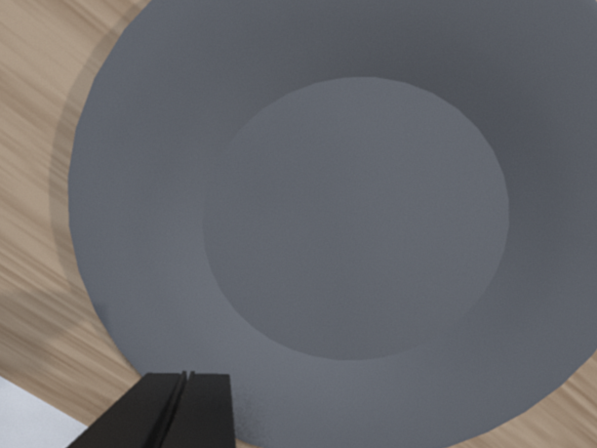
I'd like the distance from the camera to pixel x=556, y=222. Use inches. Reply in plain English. Pixel x=556, y=222 is at a depth of 5.6 inches.
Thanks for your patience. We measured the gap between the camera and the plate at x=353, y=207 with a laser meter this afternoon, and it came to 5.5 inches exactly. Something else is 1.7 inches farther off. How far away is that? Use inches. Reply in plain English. That comes to 7.2 inches.
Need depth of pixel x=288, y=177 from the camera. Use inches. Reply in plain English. The scene depth at pixel x=288, y=177 is 5.4 inches.
